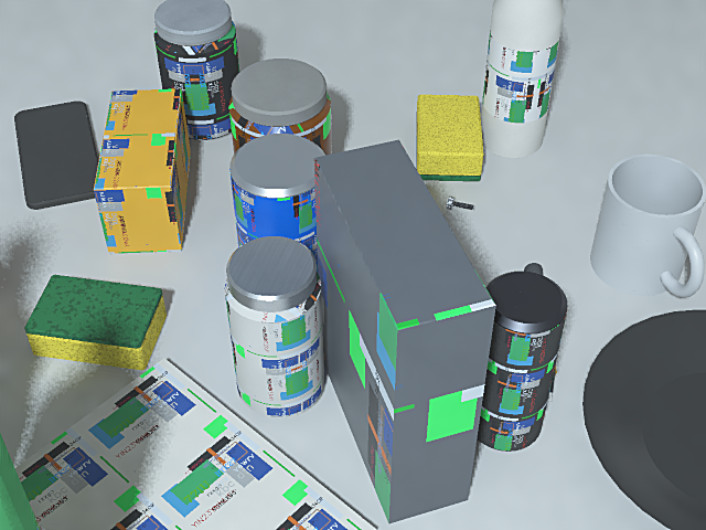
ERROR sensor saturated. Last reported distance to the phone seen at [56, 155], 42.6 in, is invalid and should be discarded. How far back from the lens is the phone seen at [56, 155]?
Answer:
37.2 in
